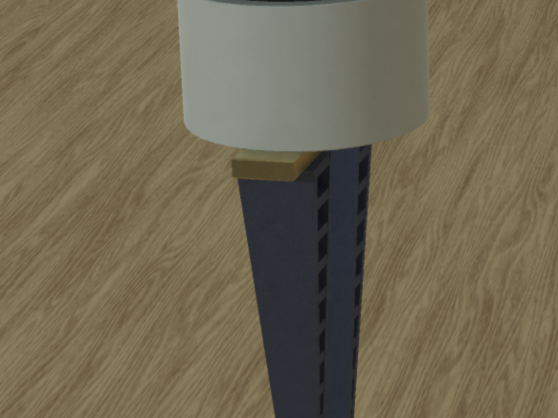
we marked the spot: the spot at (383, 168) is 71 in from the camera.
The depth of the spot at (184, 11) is 25 in.
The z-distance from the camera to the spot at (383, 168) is 71 in.
